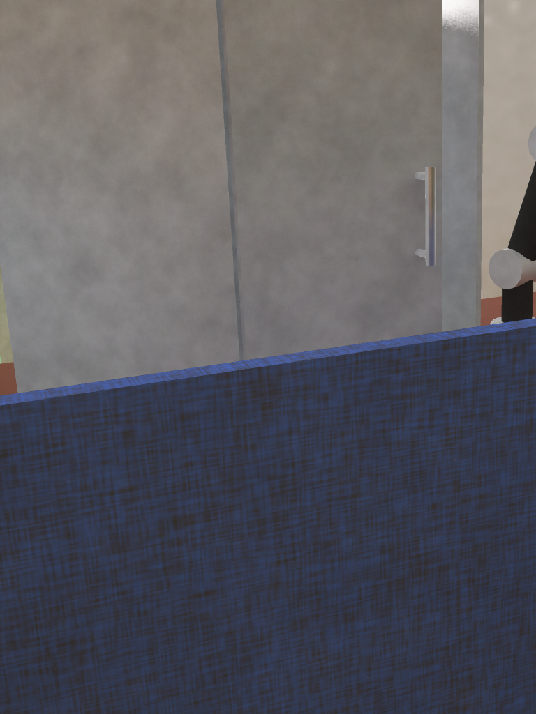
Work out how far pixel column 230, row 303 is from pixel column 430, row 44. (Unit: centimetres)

approx. 34.3 cm

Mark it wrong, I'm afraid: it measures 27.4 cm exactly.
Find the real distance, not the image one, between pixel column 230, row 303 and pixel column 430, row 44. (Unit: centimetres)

27.4 cm

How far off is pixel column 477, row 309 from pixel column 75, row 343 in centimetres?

approx. 45.6 cm

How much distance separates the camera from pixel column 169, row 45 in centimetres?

approx. 68.3 cm

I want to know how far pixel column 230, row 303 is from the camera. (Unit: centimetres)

approx. 72.7 cm

